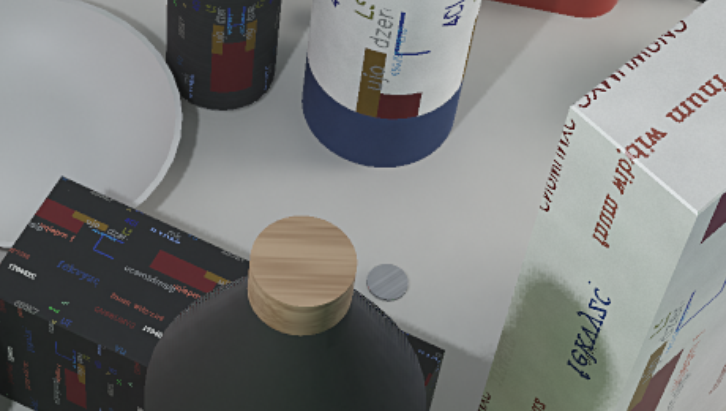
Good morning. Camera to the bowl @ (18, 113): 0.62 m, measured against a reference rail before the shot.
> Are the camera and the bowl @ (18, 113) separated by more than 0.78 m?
No.
